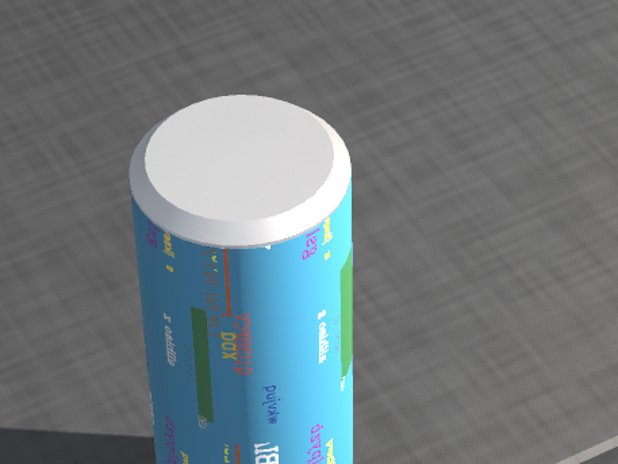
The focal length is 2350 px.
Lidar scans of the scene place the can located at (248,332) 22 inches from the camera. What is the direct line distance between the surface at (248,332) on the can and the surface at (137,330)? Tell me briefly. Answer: 5.7 inches
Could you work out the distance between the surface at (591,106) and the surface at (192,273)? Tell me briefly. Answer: Straight line: 10.1 inches.
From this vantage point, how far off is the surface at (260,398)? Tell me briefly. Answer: The depth is 22.7 inches.
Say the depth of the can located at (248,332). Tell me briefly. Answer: Depth: 22 inches.
